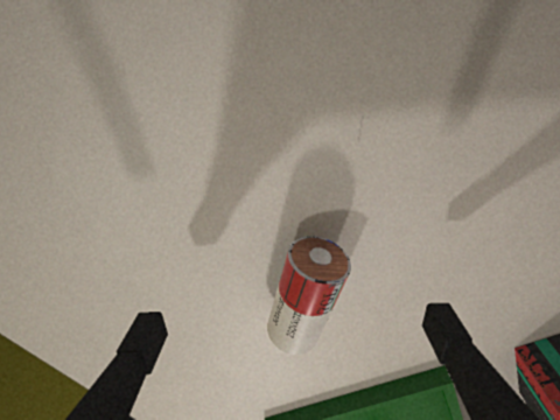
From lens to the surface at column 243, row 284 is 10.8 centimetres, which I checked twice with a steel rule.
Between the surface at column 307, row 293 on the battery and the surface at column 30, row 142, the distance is 7.6 centimetres.
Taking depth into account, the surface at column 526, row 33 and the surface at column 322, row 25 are 4.5 centimetres apart.
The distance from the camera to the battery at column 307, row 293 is 8.4 centimetres.
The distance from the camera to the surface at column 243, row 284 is 10.8 centimetres.
